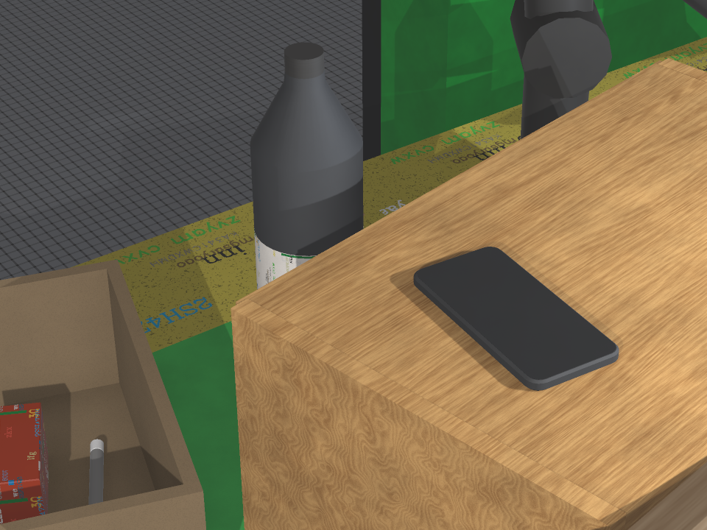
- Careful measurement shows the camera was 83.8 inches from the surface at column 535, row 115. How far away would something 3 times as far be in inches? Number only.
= 251.4
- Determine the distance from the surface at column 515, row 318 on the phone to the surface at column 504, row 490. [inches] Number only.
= 7.6
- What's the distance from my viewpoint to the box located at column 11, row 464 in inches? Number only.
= 67.1
